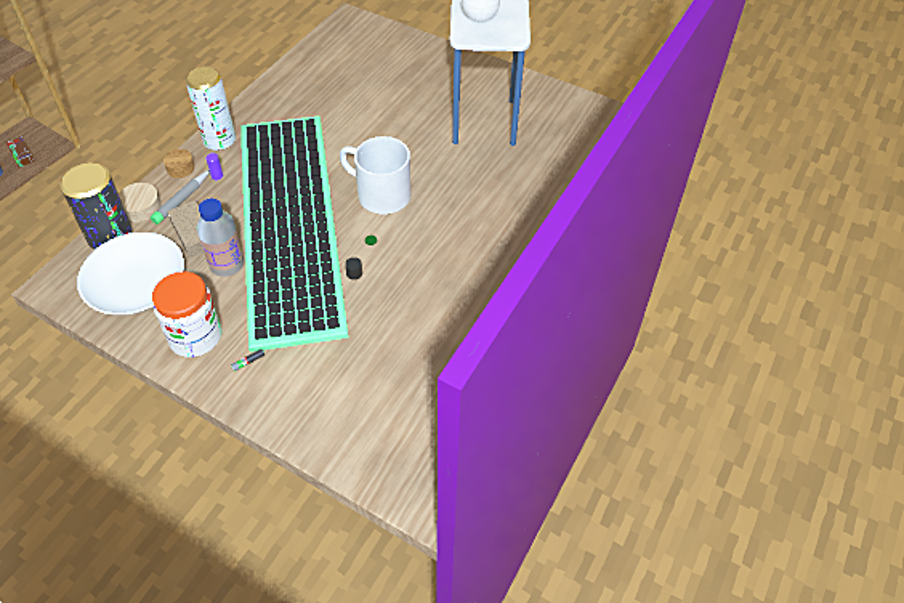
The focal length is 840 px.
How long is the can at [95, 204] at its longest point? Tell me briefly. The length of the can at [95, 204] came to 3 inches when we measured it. It's 3 inches long.
